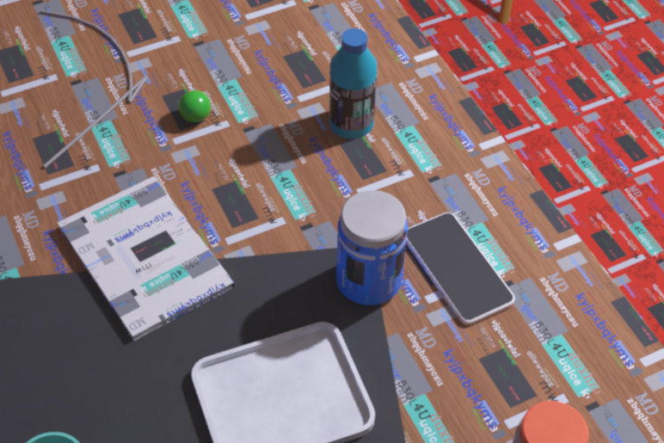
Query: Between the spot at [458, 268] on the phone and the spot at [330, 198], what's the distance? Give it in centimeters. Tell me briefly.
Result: 18cm
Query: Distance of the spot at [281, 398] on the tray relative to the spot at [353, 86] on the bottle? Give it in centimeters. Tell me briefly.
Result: Approximately 38.4cm.
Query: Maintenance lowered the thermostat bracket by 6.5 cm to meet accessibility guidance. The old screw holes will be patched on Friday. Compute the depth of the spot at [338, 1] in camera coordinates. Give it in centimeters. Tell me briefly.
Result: Approximately 153.4cm.
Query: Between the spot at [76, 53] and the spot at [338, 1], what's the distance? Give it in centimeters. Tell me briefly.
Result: roughly 36.4cm
